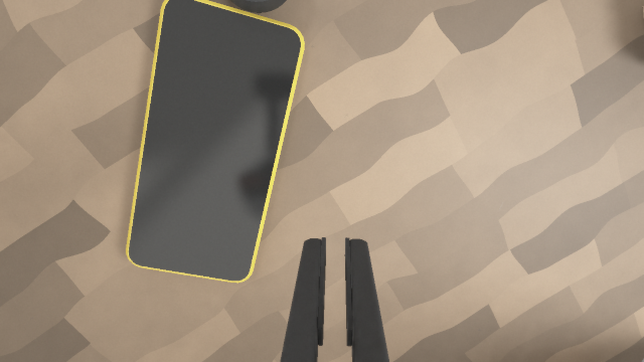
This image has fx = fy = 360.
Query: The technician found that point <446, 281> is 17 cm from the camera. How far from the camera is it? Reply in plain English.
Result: The distance between the lens and point <446, 281> is 17 cm.
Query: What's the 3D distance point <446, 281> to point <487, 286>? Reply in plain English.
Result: Taking depth into account, point <446, 281> and point <487, 286> are 2 cm apart.
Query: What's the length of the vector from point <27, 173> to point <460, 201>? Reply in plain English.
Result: A string stretched from point <27, 173> to point <460, 201> would measure 18 cm.
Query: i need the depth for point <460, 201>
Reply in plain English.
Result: Measured from the camera, point <460, 201> is 16 cm away.
